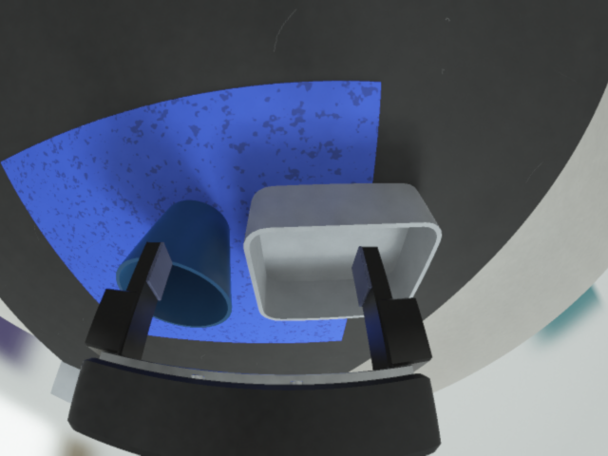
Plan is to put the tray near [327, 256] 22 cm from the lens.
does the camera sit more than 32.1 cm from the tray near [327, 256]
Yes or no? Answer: No
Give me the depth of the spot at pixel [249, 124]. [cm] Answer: 16.6 cm
